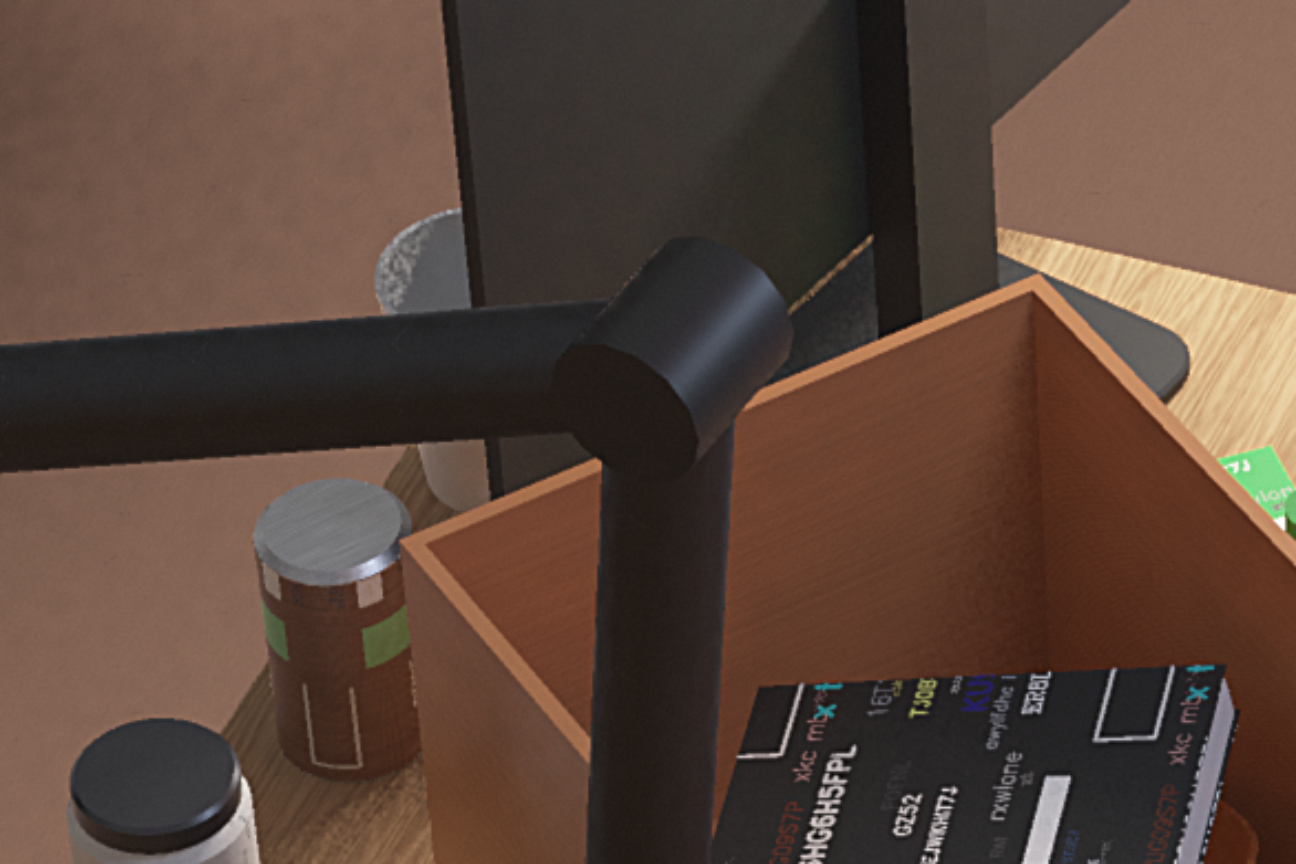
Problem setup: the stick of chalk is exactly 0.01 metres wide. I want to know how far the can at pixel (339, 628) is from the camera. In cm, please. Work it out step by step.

Actual span ≈ 5.9 cm
Edges: (267, 633), (408, 628)
Span in pixels = √((408 − 267)² + (633 − 628)²) = 141 px
Focal length ≈ 9310 px
Distance from the camera = focal length × actual span / span in pixels = 9310 × 5.9 / 141 = 389.6 cm
